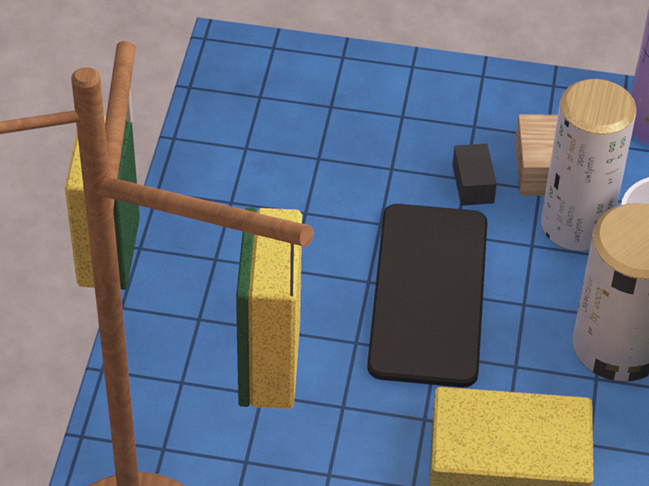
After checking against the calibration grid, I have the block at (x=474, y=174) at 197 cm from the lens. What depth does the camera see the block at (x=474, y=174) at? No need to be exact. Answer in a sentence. The camera is separated from the block at (x=474, y=174) by 197 cm.
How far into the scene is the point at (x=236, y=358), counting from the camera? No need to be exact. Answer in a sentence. The depth at the point at (x=236, y=358) is 185 cm.
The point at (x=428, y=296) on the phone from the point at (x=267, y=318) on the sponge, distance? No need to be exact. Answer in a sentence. Measured in 3D, the distance from the point at (x=428, y=296) on the phone to the point at (x=267, y=318) on the sponge is 60 cm.
